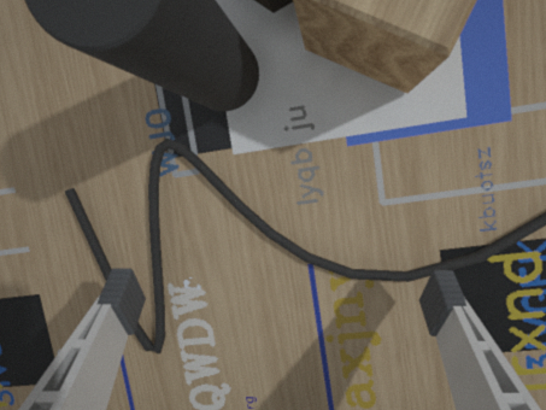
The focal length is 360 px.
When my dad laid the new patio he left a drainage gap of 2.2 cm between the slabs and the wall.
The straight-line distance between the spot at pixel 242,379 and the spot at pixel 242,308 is 4 cm.
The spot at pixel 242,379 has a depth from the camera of 17 cm.
